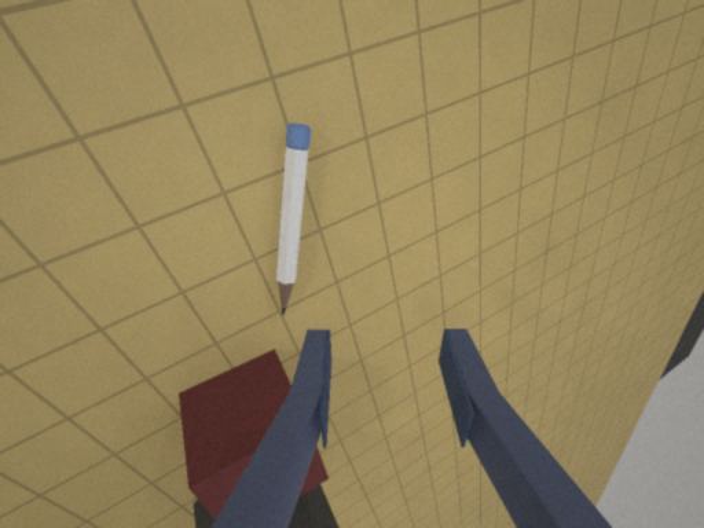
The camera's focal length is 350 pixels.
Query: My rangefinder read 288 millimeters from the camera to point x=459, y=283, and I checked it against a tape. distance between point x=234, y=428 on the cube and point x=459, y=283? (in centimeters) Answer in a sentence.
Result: I get 19.5 cm.
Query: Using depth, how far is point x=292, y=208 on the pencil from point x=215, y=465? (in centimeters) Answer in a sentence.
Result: It comes to 13.1 cm.
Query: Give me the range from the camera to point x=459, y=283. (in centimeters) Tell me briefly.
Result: 28.8 cm.
